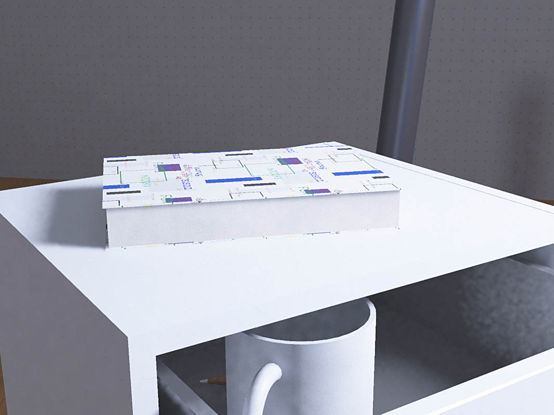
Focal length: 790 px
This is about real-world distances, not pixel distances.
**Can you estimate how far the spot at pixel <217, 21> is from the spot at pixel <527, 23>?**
1.645 m

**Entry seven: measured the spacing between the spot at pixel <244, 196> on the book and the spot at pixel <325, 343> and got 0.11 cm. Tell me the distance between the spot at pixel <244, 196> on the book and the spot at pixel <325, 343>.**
0.11 cm can't be right. It looks like about 0.11 m.

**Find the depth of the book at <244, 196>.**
0.472 m

